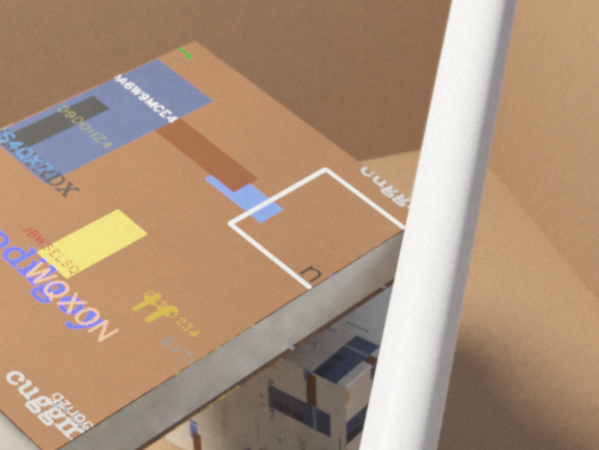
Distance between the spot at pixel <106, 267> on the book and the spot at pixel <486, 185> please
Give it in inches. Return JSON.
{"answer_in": 14.7}
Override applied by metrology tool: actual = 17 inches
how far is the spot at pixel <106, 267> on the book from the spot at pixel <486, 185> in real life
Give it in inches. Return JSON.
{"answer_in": 17}
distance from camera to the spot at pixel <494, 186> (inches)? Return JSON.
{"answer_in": 39.4}
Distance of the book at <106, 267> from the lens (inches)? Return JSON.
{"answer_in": 24.4}
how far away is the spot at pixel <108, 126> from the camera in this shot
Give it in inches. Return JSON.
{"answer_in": 26.9}
